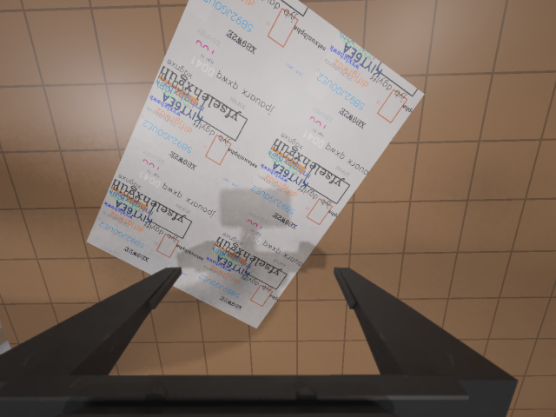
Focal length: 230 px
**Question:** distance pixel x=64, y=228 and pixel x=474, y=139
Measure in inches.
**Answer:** 16.4 inches

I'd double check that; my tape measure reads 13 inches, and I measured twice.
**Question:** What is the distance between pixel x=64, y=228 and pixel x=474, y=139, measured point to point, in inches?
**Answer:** 13 inches

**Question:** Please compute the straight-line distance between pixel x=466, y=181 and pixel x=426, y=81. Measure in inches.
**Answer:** 3.2 inches

